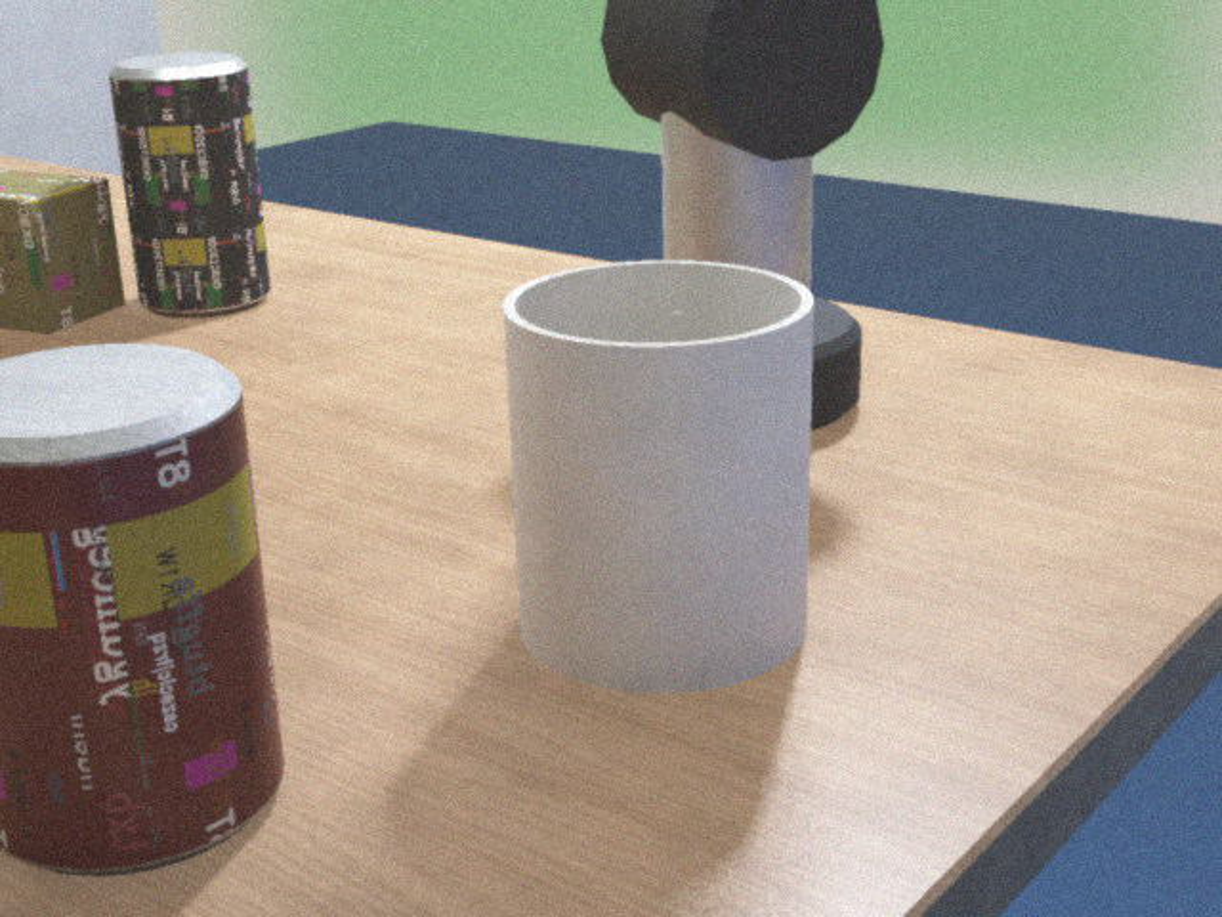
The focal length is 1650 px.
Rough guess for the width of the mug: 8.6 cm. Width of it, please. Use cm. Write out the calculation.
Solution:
Distance ≈ 46.5 cm
Opposite edges: (512, 476), (808, 476)
Size in pixels = 808 − 512 = 296 px
True size = distance × size in pixels ÷ focal length = 46.5 × 296 ÷ 1650 = 8.3 cm
